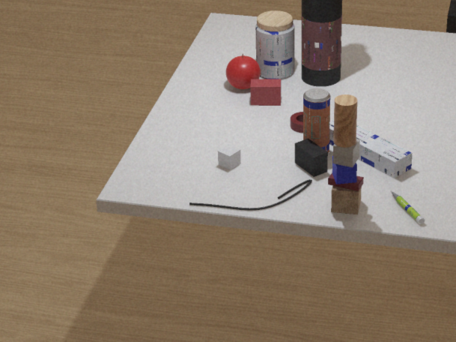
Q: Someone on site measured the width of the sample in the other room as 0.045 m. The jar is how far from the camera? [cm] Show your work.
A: True size ~ 8.2 cm
Edge pixels: (256, 45), (293, 45)
Size in the image = 293 - 256 = 37 px
Focal length ~ 1210 px
Depth = focal length * true size / size in the image = 1210 * 8.2 / 37 = 268.2 cm
